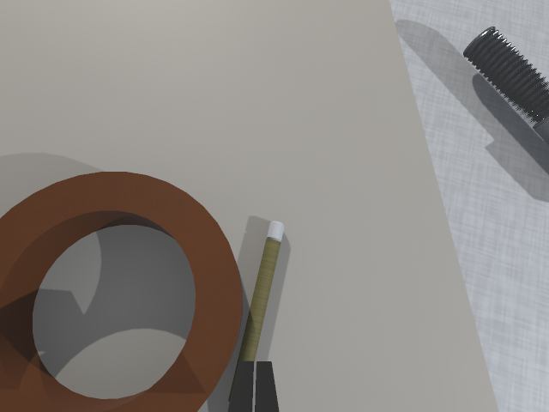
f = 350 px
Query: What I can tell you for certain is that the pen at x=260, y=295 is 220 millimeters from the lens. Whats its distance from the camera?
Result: It's 220 millimeters away.
